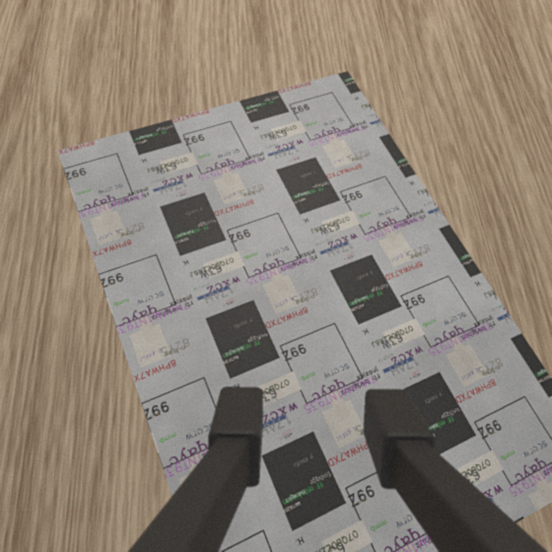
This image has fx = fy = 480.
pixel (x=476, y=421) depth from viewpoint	9.9 inches.
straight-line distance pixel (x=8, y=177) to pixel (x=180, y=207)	4.2 inches.
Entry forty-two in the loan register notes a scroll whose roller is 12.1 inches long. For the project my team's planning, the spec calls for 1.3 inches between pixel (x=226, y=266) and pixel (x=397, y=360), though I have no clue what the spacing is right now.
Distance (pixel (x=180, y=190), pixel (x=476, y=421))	8.5 inches.
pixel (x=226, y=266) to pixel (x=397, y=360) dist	4.3 inches.
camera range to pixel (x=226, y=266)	10.9 inches.
